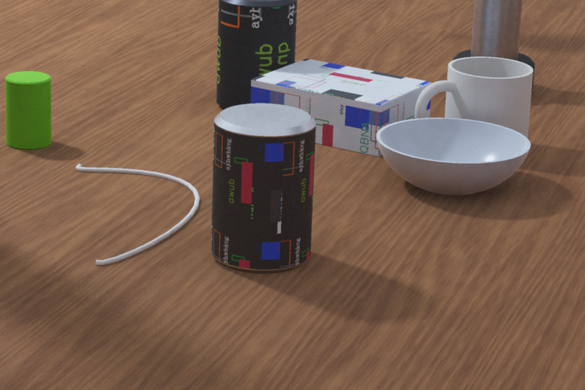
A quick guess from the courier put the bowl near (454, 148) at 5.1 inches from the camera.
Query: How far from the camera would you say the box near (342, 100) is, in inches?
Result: approximately 62.1 inches
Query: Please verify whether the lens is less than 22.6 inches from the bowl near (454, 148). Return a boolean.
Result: false
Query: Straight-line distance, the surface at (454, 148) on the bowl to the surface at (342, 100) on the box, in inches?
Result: approximately 4.3 inches
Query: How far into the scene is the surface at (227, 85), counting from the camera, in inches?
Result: approximately 66.1 inches
